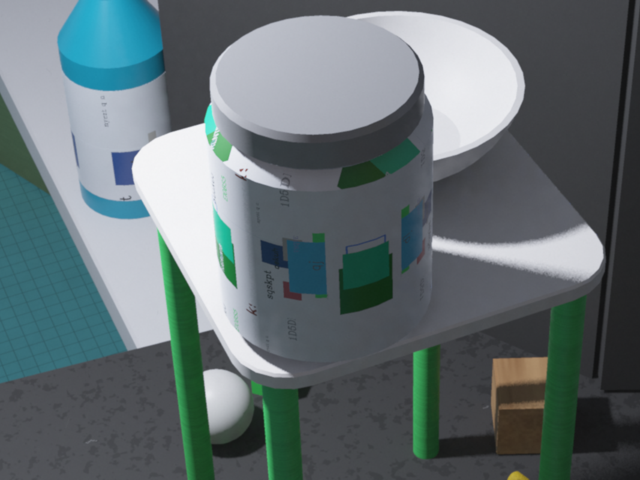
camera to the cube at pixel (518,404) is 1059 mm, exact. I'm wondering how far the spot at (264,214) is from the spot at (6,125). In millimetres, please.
2128 mm.

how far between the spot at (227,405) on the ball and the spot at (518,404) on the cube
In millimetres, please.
177 mm.

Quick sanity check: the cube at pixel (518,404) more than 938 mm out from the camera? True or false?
True.

